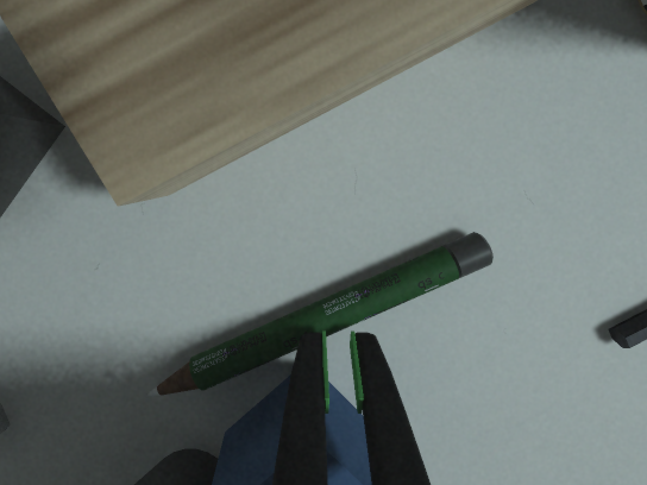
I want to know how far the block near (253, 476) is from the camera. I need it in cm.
The z-distance from the camera to the block near (253, 476) is 11.1 cm.
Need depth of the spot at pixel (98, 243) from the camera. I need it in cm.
The range from the camera to the spot at pixel (98, 243) is 13.3 cm.
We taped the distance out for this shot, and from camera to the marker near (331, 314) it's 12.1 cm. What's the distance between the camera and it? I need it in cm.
The marker near (331, 314) sits 12.1 cm from the camera.
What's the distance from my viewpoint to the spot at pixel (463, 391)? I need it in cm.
The spot at pixel (463, 391) sits 14.3 cm from the camera.
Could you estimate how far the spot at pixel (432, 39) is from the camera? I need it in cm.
Measured from the camera, the spot at pixel (432, 39) is 8.4 cm away.
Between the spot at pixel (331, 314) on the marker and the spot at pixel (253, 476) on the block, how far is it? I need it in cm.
Between the spot at pixel (253, 476) on the block and the spot at pixel (331, 314) on the marker, the distance is 4.9 cm.
